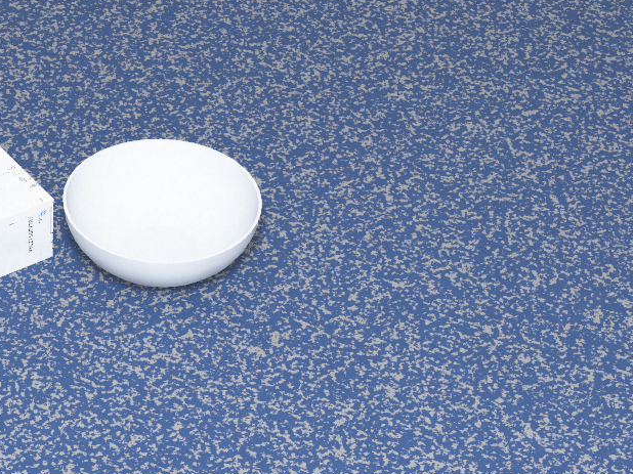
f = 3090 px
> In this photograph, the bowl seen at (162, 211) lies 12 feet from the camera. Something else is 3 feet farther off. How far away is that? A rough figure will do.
15 feet
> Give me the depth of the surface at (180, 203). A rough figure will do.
approximately 12 feet
